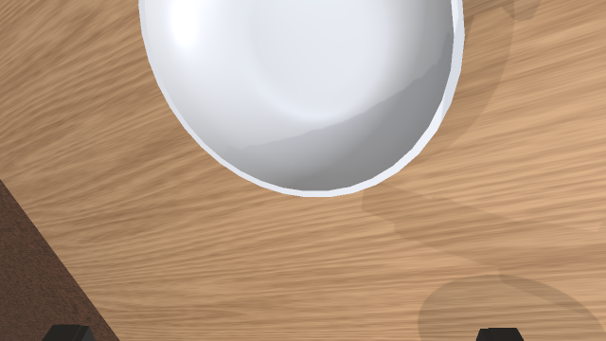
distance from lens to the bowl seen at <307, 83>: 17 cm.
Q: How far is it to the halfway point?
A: 8.5 cm.
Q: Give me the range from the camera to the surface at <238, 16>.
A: 16.8 cm.
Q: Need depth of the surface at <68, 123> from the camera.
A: 24.6 cm.
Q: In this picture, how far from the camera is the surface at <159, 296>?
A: 29.8 cm.
